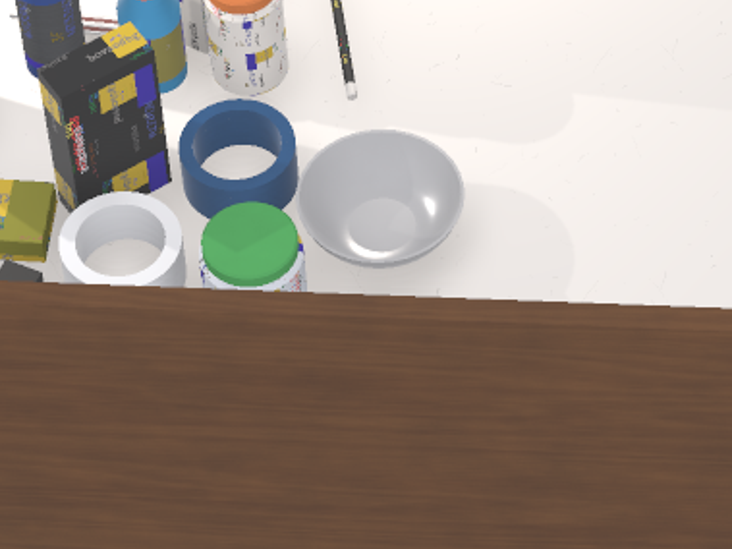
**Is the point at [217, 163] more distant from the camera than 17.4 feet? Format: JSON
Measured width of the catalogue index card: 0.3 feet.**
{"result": false}

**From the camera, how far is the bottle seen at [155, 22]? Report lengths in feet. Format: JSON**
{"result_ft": 11.6}

